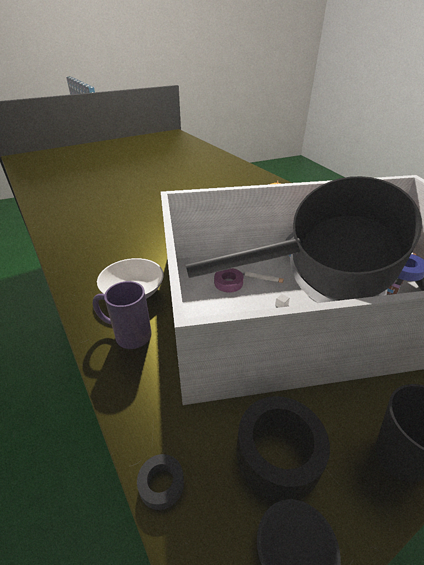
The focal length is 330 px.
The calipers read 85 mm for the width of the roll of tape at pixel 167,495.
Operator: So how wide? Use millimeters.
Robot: 85
